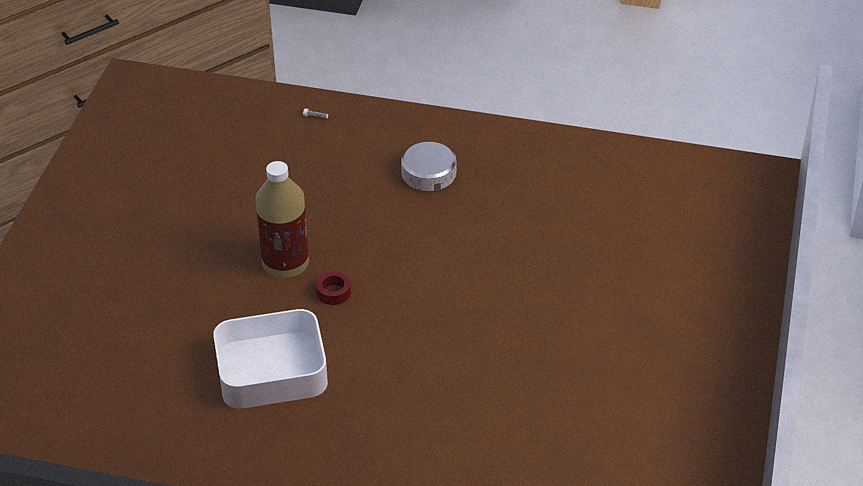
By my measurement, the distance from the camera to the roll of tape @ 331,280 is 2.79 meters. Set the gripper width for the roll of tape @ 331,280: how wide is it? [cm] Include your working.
Distance = 279.0 cm (given)
Opposite edges: (316, 288), (350, 288)
Size in the image = 350 − 316 = 34 px
Focal length ≈ 1680 px
True size = distance × size in the image / focal length = 279.0 × 34 / 1680 = 5.6 cm
